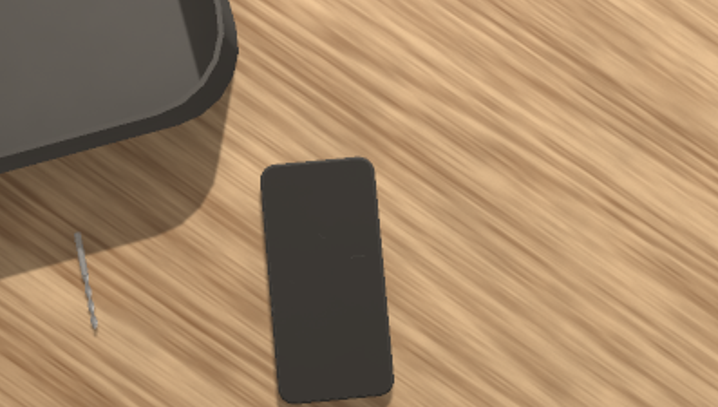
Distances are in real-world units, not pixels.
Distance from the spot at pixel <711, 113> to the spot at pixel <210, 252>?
~32.5 cm
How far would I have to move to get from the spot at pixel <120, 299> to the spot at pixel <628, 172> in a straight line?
~32.4 cm
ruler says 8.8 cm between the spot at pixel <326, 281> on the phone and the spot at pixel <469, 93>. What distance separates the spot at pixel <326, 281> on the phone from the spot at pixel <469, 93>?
8.8 cm
